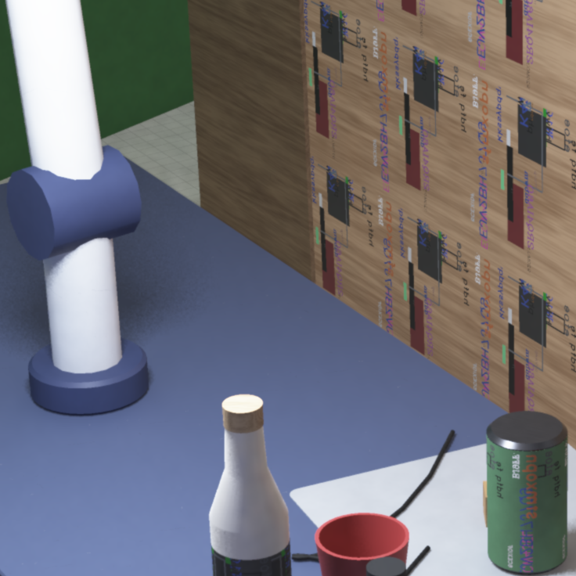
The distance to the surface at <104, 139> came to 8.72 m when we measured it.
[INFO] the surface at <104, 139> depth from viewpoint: 8.72 m
